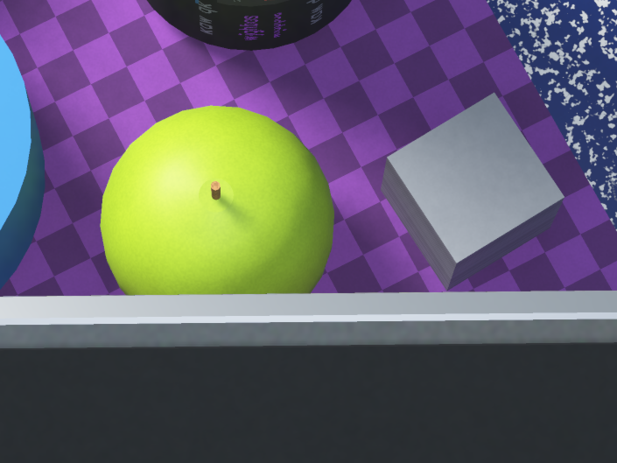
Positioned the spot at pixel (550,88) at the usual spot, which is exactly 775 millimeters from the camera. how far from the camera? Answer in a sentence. The spot at pixel (550,88) is at a depth of 775 millimeters.
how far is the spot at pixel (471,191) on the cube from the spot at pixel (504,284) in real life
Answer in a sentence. The straight-line distance between the spot at pixel (471,191) on the cube and the spot at pixel (504,284) is 44 millimeters.
